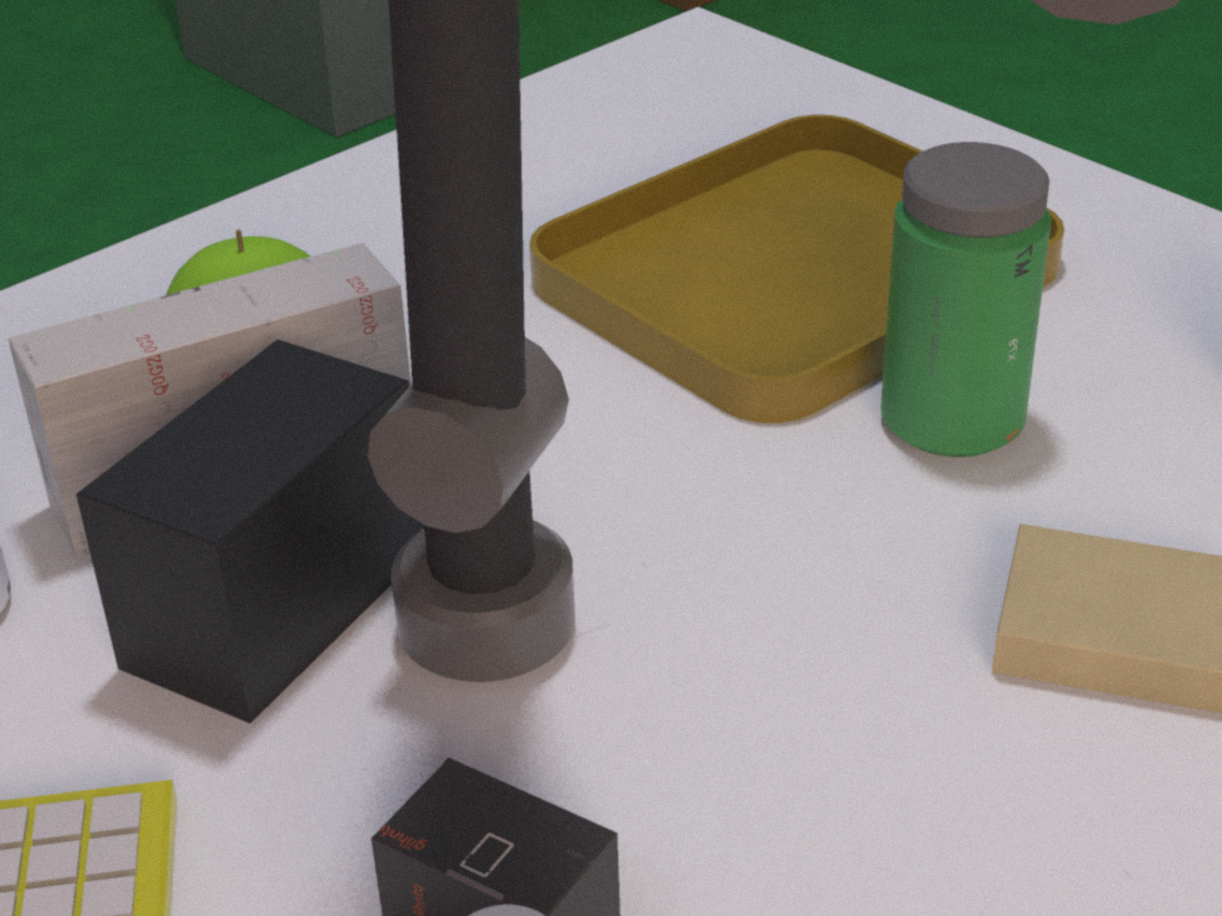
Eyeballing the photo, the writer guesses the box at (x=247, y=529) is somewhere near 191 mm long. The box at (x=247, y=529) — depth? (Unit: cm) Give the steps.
True span: about 15.1 cm
Edge pixels: (115, 655), (399, 377)
Span in pixels = sqrt((399 - 115)^2 + (655 - 377)^2) = 397 px
Focal length: about 1900 px
Depth = focal length * true span / span in pixels = 1900 * 15.1 / 397 = 72.3 cm
